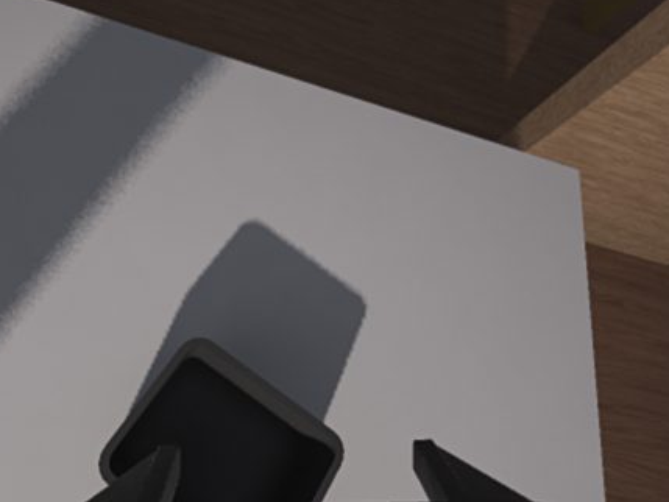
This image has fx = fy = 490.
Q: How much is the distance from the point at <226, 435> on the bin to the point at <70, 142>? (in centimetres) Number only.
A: 26.5
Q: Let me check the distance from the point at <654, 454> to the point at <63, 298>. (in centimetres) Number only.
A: 182.8
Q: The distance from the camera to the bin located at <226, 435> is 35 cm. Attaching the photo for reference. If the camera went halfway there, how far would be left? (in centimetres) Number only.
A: 17.5
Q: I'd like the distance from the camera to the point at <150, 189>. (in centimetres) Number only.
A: 39.1
